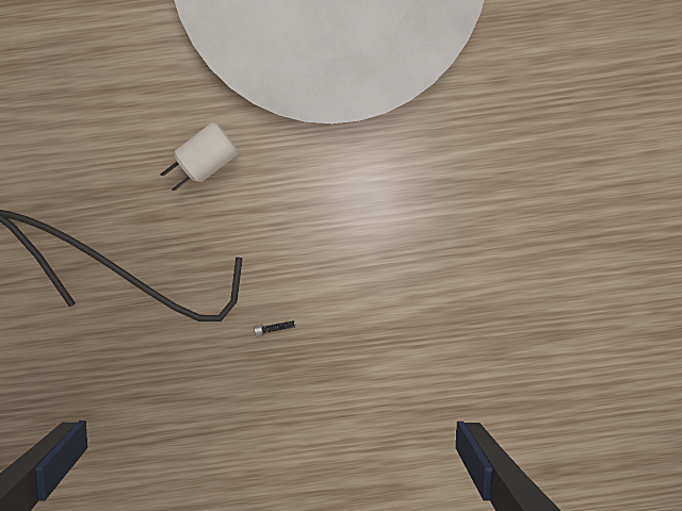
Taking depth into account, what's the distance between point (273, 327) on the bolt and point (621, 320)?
10.2in
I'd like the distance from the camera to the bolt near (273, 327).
15in
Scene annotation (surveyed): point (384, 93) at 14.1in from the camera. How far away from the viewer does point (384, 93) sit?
14.1in
